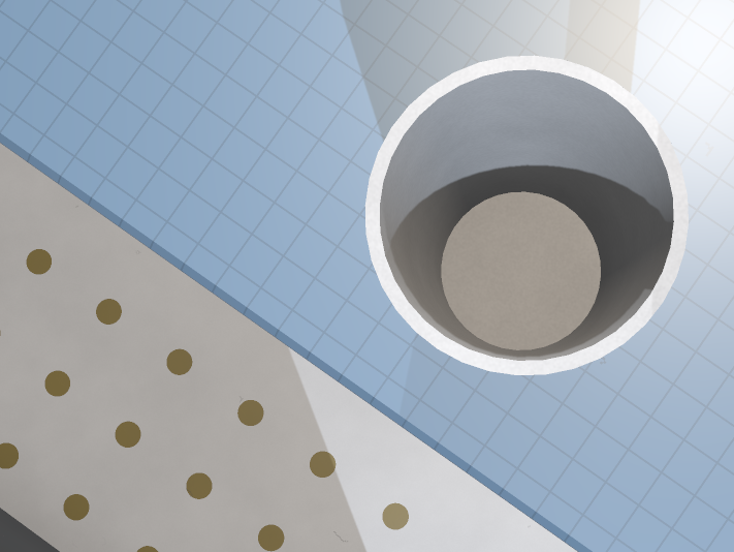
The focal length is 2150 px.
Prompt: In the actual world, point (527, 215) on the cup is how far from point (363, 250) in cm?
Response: Around 4.3 centimetres, point to point.

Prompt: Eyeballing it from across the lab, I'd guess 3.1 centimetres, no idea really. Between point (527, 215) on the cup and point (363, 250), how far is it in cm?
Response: Around 4.3 centimetres.

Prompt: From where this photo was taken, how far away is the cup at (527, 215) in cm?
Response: Somewhere near 54.7 centimetres.

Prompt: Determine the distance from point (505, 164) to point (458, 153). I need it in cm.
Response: Around 2.9 centimetres.

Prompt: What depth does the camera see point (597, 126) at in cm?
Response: It's about 46.9 centimetres away.

